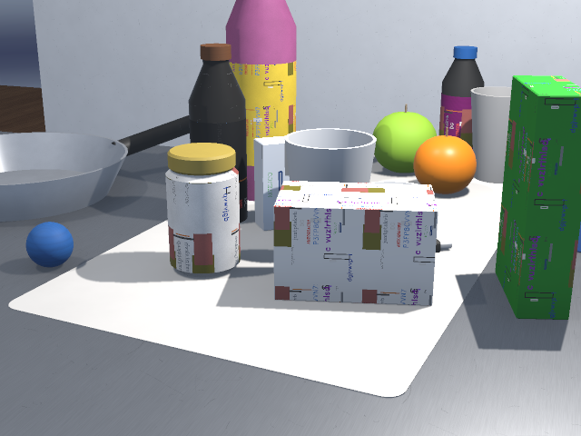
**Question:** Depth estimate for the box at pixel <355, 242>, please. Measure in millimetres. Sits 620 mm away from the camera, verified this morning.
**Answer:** 620 mm

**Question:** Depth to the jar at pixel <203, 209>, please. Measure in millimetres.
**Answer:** 661 mm

